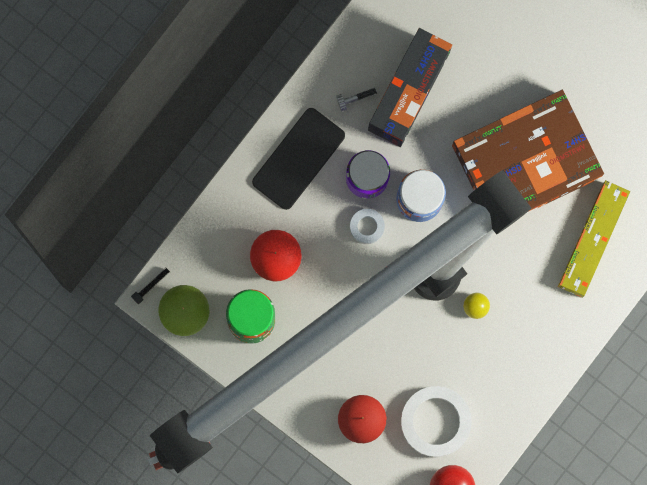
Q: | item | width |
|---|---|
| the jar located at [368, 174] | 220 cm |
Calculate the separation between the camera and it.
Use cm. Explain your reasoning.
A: 220 cm can't be right, so I'll go by the picture.
Physical size ≈ 7.0 cm
Opposite edges: (346, 174), (389, 174)
Size in the image = 389 − 346 = 43 px
Focal length ≈ 3090 px
Distance = focal length × physical size / size in the image = 3090 × 7.0 / 43 = 503.0 cm
